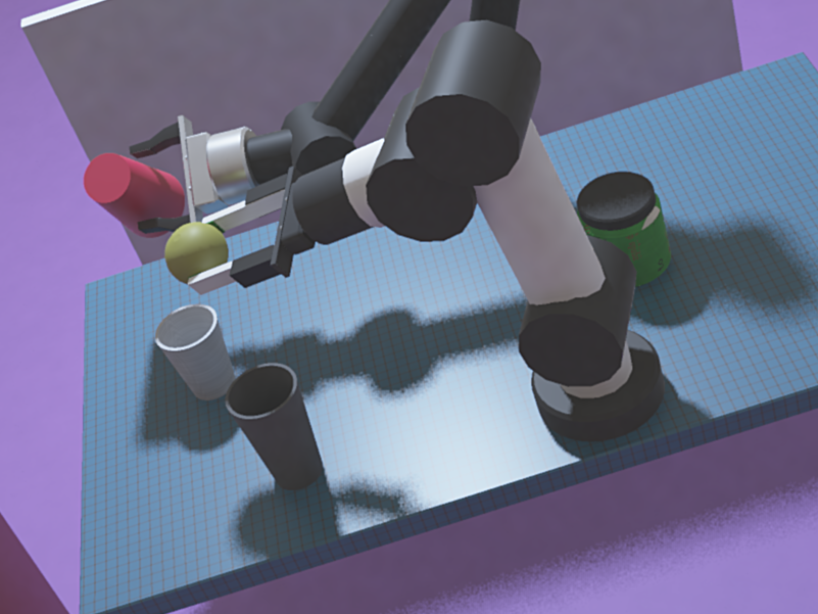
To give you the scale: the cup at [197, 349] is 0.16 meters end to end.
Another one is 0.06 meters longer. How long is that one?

0.22 meters

